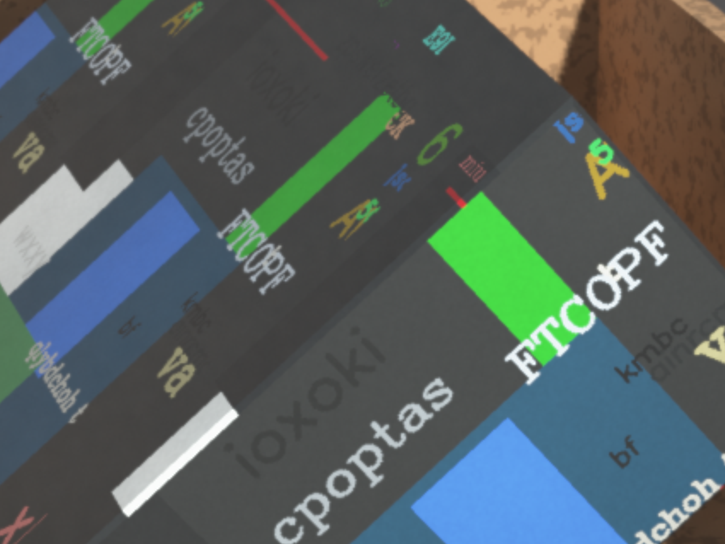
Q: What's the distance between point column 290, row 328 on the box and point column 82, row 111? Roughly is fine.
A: ~11 cm
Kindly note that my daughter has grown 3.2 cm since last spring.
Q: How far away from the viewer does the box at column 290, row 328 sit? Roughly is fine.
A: ~53 cm
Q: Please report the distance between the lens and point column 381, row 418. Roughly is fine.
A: ~53 cm
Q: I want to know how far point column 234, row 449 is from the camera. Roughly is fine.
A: ~53 cm
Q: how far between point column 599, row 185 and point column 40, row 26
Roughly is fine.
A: ~16 cm
